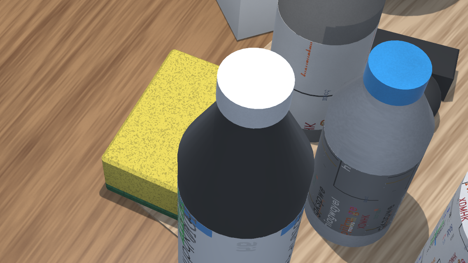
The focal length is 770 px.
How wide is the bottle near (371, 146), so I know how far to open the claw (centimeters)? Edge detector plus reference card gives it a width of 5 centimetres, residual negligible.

5 centimetres

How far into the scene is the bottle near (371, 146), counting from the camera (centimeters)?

approximately 36 centimetres

